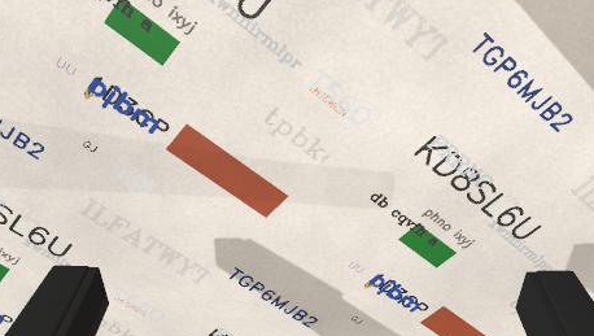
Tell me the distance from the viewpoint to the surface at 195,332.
15.2 cm
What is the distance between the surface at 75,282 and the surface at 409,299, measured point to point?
8.4 cm
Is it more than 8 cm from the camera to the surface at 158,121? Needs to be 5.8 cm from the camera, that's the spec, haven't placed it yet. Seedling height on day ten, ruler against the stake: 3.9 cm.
yes
